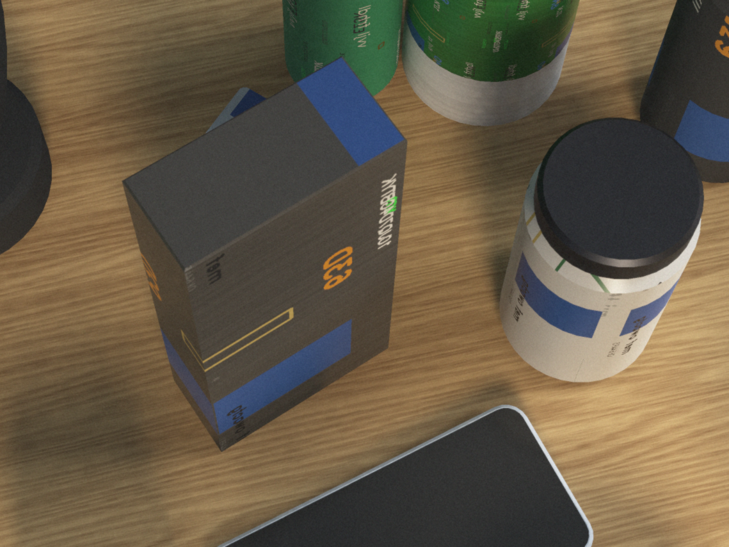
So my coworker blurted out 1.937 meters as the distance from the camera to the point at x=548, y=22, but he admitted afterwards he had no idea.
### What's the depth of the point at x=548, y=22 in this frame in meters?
0.671 m

